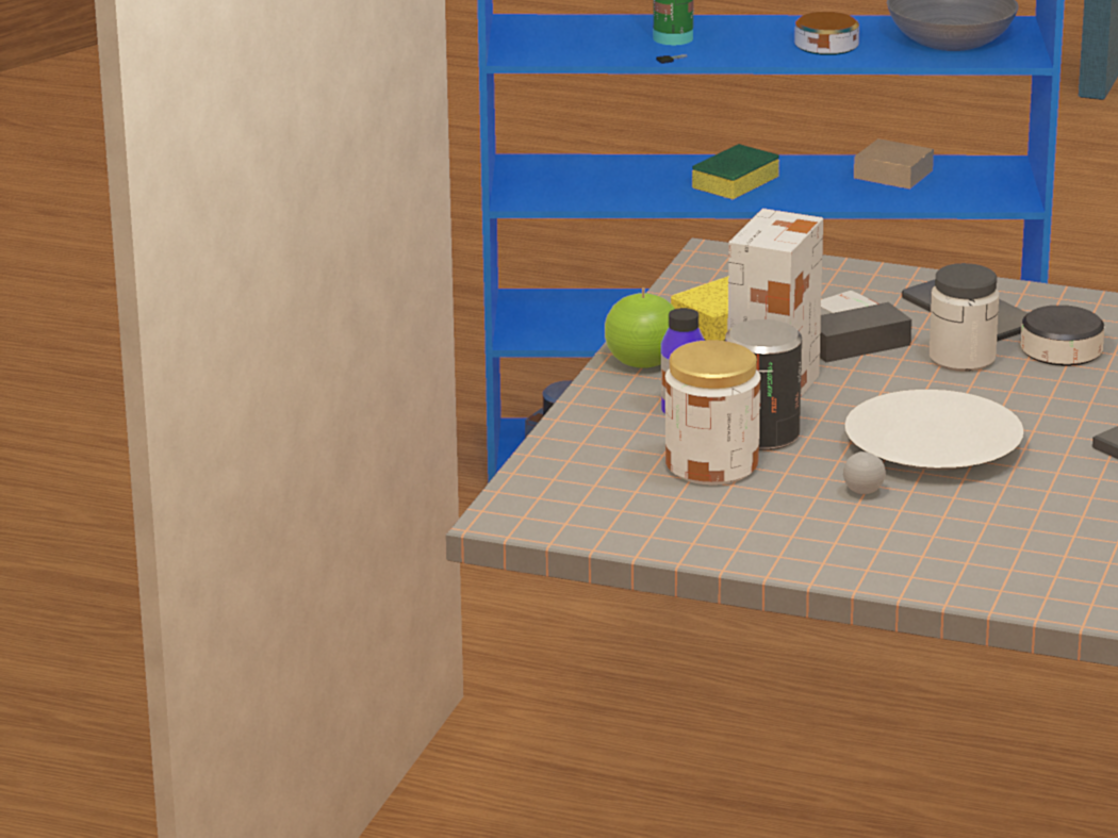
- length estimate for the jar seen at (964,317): 0.11 m
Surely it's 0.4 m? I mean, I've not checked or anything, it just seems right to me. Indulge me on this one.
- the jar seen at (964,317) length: 0.11 m
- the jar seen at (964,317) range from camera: 3.29 m
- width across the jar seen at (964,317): 0.07 m
